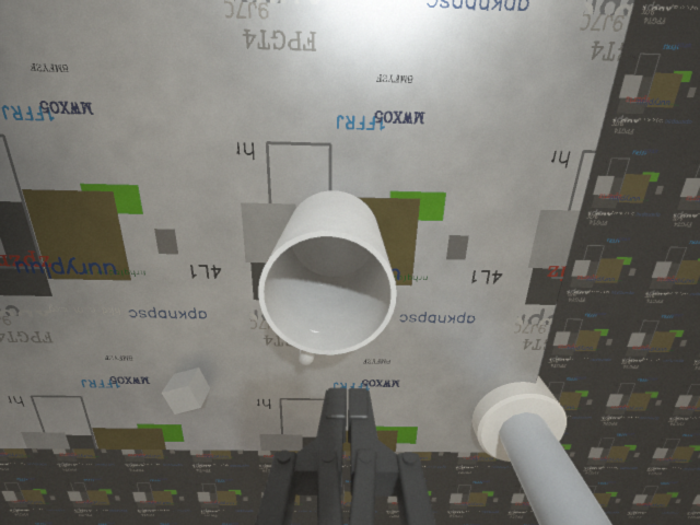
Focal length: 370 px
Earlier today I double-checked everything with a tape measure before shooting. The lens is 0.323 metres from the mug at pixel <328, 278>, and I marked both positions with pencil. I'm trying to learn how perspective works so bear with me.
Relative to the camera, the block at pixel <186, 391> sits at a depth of 0.342 metres.
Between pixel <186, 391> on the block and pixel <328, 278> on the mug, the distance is 0.169 metres.
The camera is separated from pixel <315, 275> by 0.321 metres.
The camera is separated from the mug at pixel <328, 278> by 0.323 metres.
